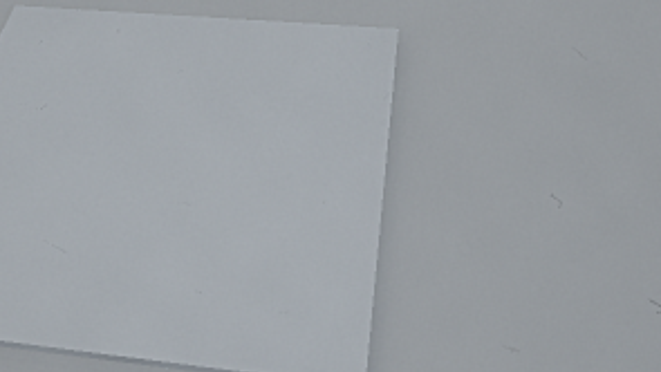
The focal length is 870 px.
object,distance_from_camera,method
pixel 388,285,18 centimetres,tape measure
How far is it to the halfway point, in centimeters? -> That would be 9 centimetres.
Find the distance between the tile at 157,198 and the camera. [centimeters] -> Measured from the camera, the tile at 157,198 is 19 centimetres away.
